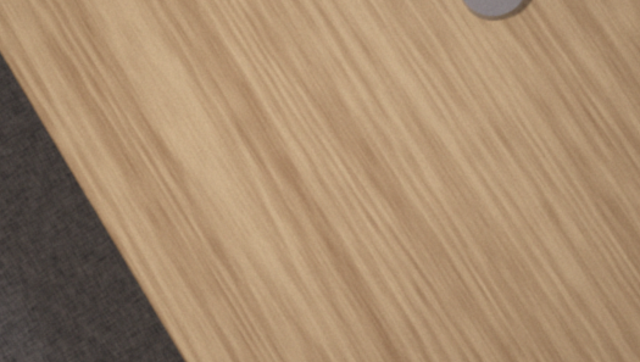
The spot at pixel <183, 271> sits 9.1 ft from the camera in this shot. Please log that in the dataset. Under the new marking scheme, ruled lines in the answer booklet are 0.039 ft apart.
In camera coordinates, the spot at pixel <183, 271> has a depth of 9.1 ft.
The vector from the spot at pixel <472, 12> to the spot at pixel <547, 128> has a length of 0.7 ft.
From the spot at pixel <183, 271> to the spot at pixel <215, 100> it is 0.8 ft.
